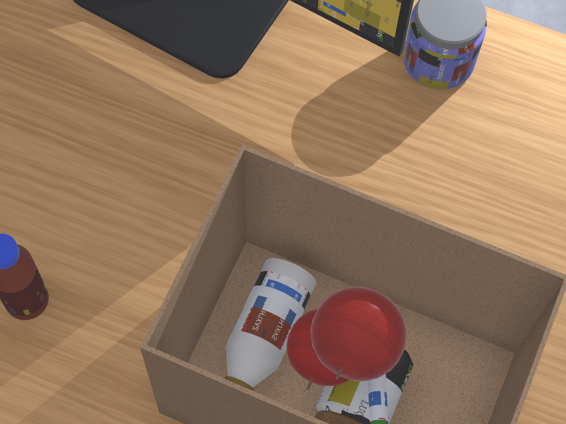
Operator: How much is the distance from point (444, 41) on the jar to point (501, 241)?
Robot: 213 mm
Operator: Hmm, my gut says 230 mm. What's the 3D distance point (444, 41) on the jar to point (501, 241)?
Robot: 213 mm
